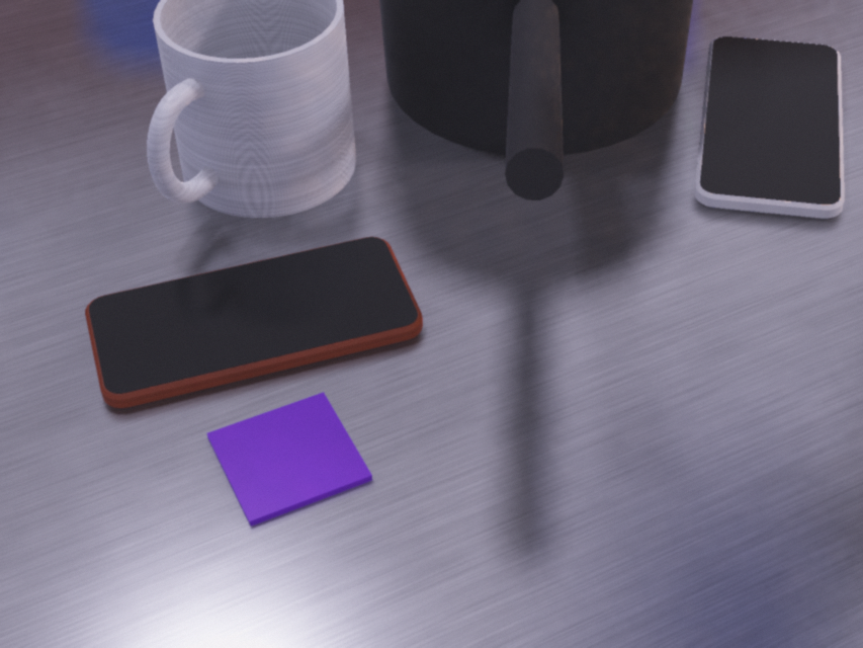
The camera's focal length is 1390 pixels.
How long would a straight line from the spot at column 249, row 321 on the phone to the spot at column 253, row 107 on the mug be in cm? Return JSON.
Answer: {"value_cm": 10.1}
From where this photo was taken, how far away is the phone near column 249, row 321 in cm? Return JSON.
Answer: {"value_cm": 61.7}
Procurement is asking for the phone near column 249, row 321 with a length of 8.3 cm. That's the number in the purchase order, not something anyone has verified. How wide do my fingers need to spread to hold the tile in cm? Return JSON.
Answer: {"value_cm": 5.2}
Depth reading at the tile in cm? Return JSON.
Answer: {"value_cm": 56.5}
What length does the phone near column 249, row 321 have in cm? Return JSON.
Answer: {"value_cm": 14.2}
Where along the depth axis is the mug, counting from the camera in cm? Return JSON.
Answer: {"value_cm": 64}
